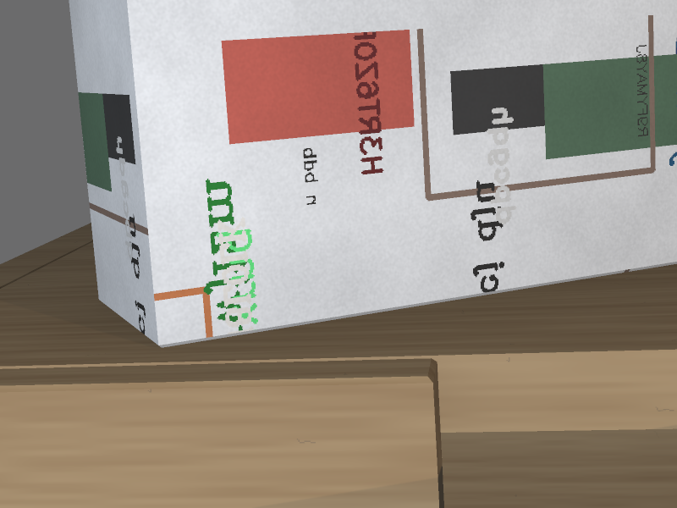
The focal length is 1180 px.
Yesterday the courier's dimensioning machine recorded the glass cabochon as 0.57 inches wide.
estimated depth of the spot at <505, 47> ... 11 inches
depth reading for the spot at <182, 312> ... 10 inches
